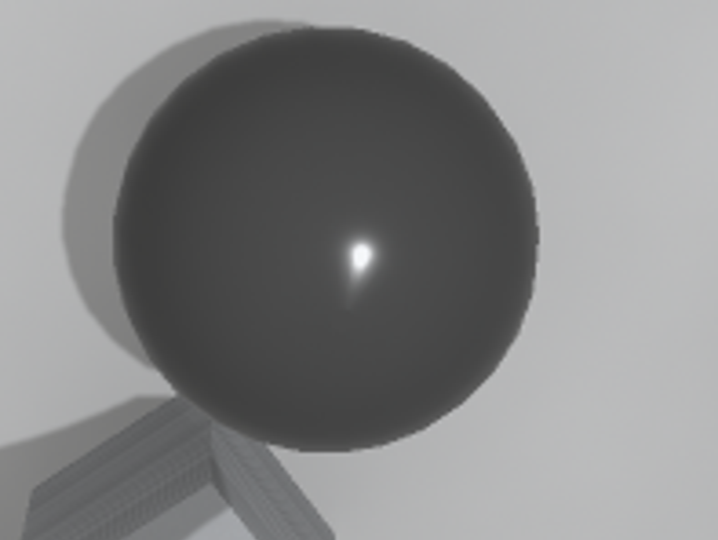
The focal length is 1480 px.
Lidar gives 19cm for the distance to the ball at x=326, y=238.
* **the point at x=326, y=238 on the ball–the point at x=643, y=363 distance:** 10cm
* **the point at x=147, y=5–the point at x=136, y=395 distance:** 7cm
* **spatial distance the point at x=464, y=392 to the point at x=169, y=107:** 6cm
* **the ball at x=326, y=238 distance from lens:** 19cm
